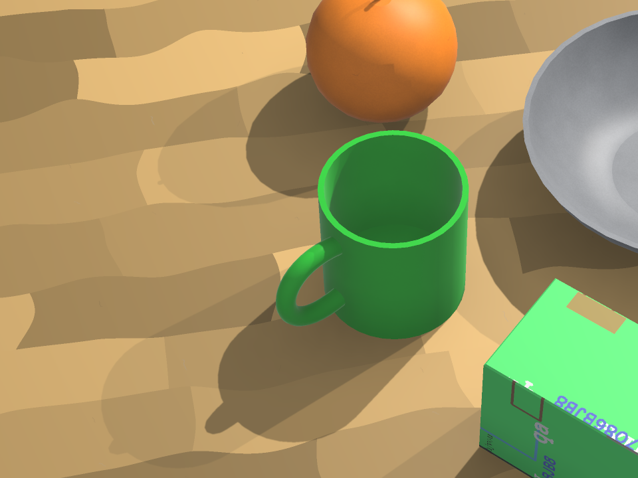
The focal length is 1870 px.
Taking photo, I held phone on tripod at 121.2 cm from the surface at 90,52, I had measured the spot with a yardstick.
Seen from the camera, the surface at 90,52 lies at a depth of 121.2 cm.
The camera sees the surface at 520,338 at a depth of 96.5 cm.
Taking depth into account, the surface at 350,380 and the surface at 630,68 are 27.6 cm apart.
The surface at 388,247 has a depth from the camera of 99.9 cm.
